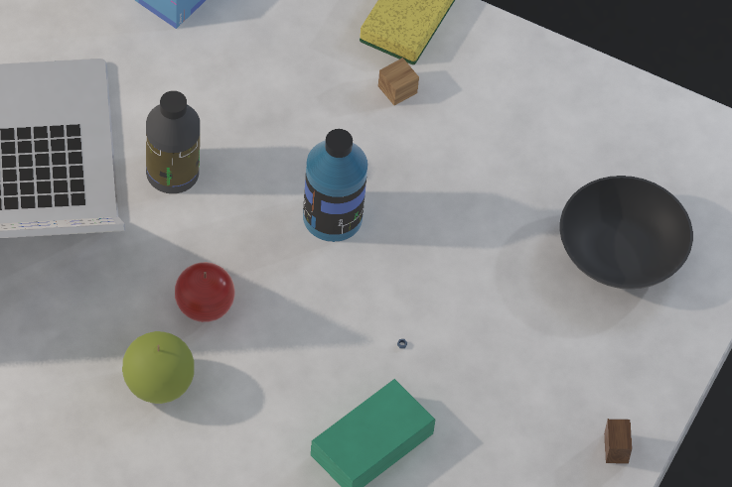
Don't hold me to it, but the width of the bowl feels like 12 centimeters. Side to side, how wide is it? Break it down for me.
Depth ≈ 370.8 cm
Opposite edges: (560, 232), (692, 232)
Span in pixels = 692 − 560 = 132 px
Focal length ≈ 3310 px
Real span = depth × span in pixels ÷ focal length = 370.8 × 132 ÷ 3310 = 14.8 cm
